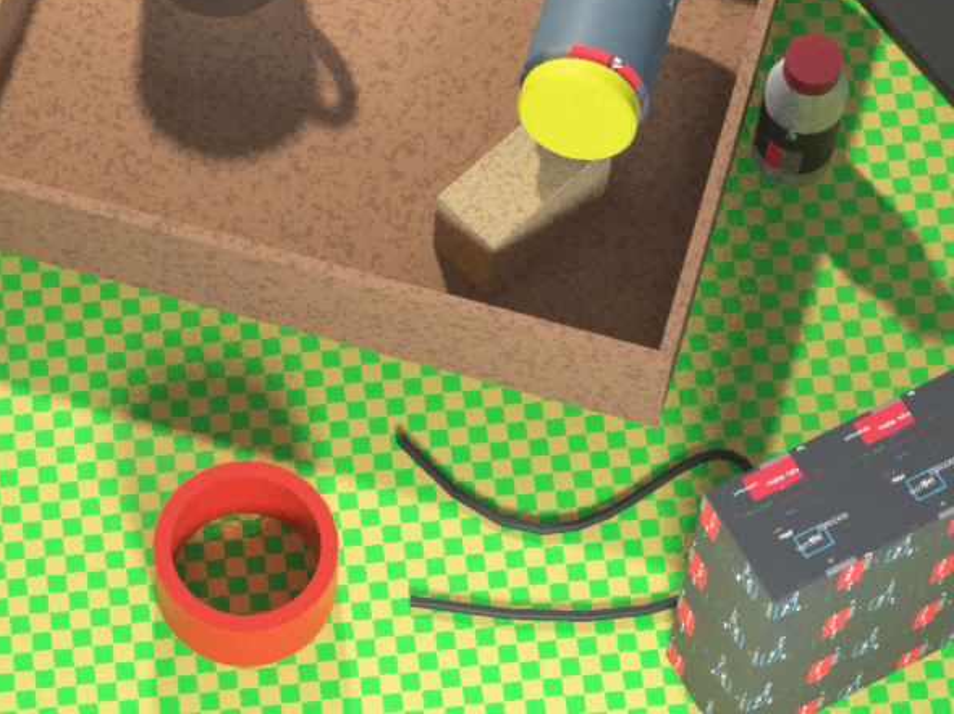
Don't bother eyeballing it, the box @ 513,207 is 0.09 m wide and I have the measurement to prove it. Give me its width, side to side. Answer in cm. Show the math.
Physical size = 9.0 cm, as given
So the width is 9.0 cm.
